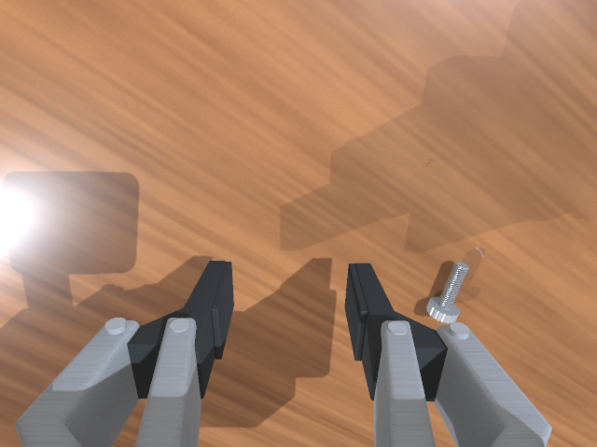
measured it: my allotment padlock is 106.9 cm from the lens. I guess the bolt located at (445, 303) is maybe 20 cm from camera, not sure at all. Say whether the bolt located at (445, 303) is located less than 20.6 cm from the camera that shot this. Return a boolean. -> true
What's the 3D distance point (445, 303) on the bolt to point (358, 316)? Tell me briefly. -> Estimated: 6.1 cm.
